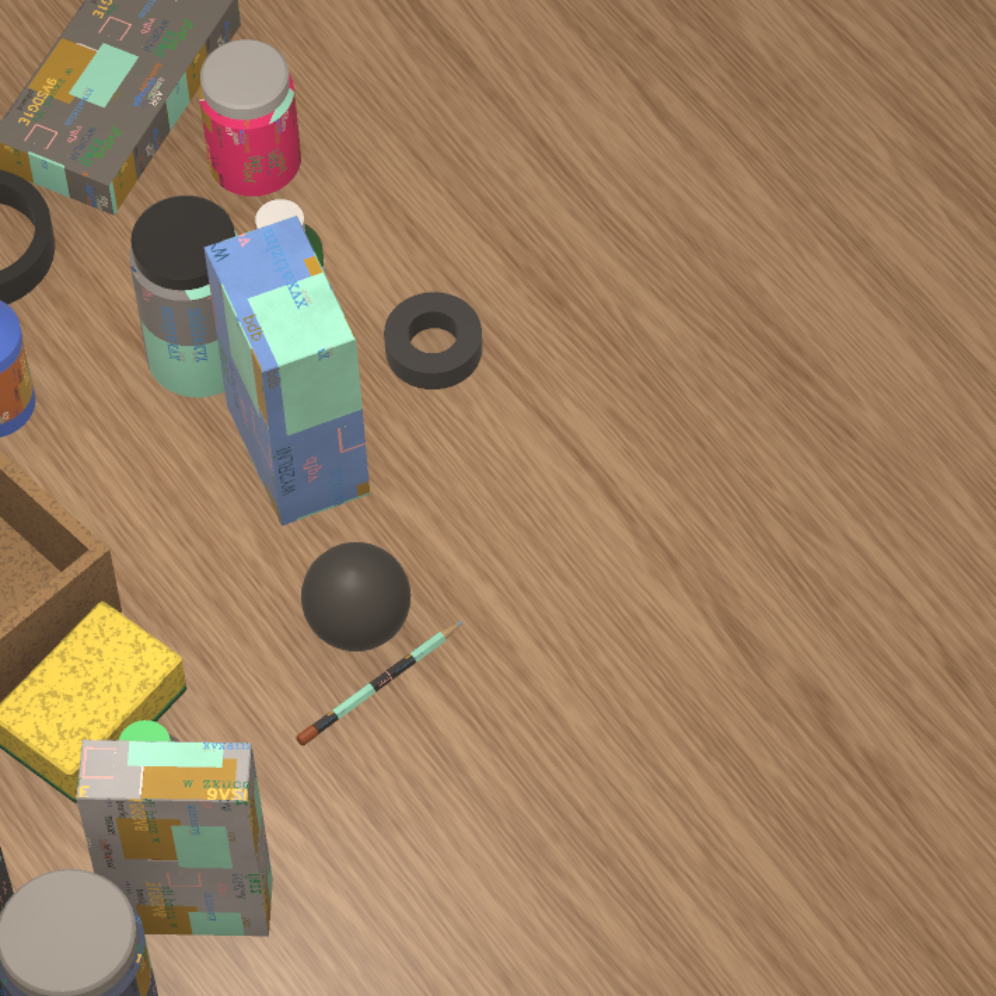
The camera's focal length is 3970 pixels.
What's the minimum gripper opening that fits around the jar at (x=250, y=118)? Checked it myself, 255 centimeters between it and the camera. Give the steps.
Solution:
Depth = 255.0 cm (given)
Edge pixels: (204, 124), (295, 111)
Size in pixels = √((295 - 204)² + (124 - 111)²) = 92 px
Real size = depth × size in pixels / focal length = 255.0 × 92 / 3970 = 5.9 cm
